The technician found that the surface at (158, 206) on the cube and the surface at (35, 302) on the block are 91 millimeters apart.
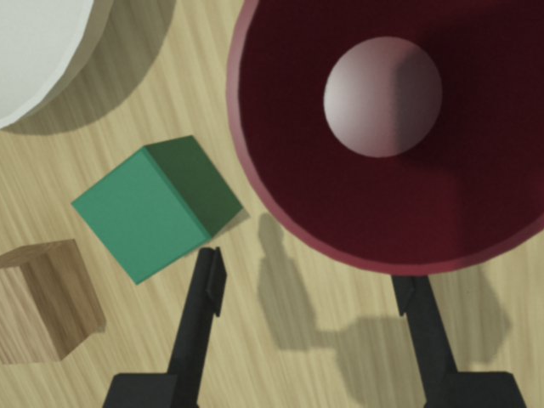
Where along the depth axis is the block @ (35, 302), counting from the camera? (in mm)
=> 171 millimeters.
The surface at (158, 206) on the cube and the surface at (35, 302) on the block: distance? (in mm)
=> 91 millimeters.
